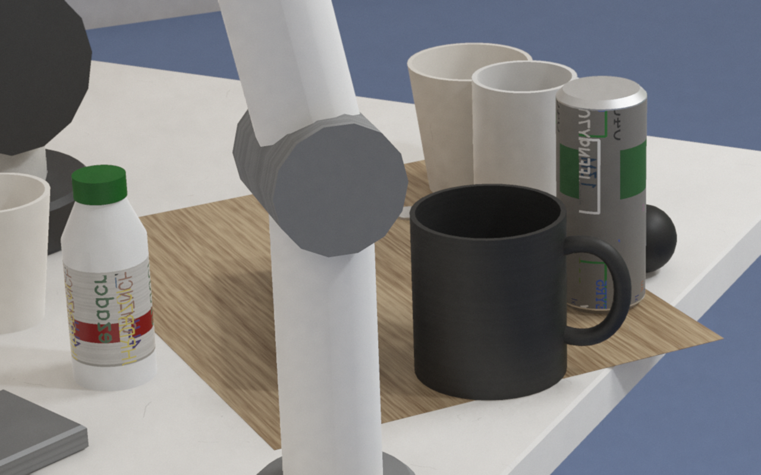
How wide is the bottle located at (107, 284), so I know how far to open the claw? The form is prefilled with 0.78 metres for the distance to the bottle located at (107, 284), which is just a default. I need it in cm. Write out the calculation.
Depth: about 131.4 cm
Endpoints: (64, 281), (150, 274)
Apparent size = sqrt((150 - 64)^2 + (281 - 274)^2) = 86 px
Focal length: about 2360 px
True size = depth * apparent size / focal length = 131.4 * 86 / 2360 = 4.8 cm
